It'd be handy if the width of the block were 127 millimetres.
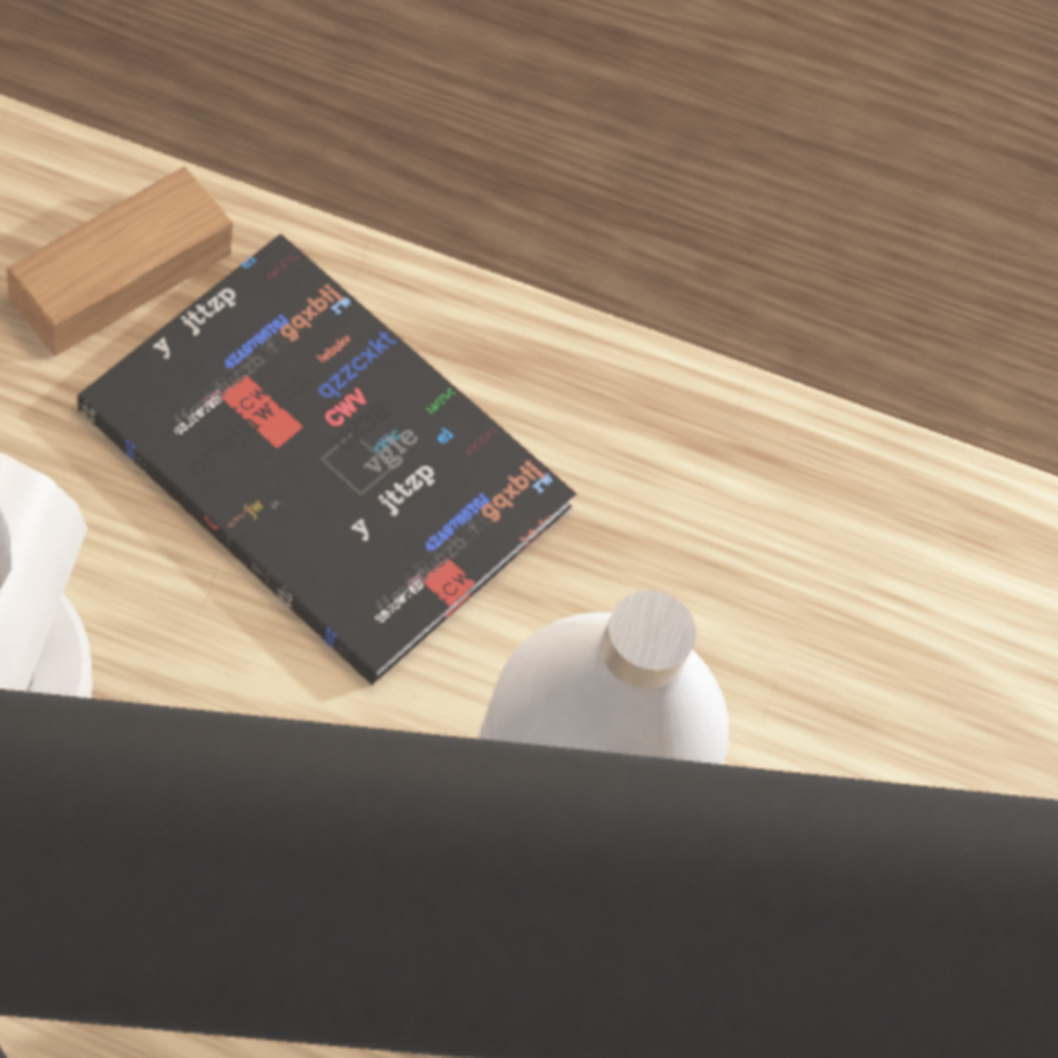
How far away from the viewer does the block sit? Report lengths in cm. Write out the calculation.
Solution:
Real span ≈ 5.0 cm
Edges: (95, 217), (145, 302)
Span in pixels = √((145 − 95)² + (302 − 217)²) = 99 px
Focal length ≈ 2400 px
Depth = focal length × real span / span in pixels = 2400 × 5.0 / 99 = 121.2 cm
